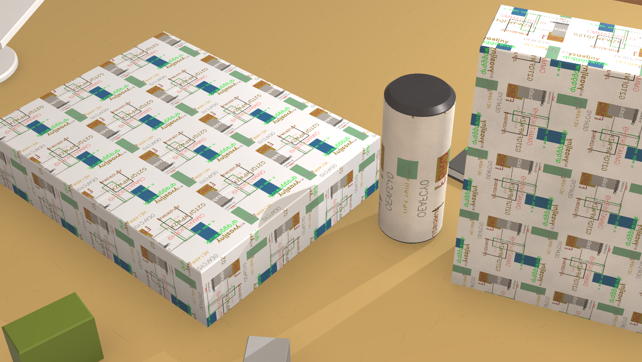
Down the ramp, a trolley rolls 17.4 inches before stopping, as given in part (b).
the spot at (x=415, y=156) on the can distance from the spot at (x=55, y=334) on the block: 11.2 inches
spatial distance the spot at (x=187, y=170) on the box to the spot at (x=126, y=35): 12.8 inches
